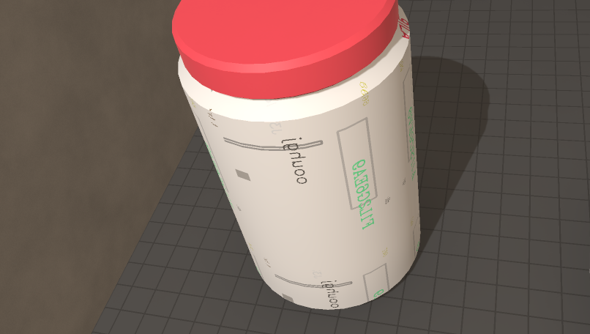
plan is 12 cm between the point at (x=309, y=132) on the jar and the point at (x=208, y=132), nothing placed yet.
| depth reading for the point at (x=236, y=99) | 21 cm |
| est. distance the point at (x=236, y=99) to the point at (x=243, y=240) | 15 cm |
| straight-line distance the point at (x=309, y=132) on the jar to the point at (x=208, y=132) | 4 cm |
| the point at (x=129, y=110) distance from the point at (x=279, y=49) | 34 cm |
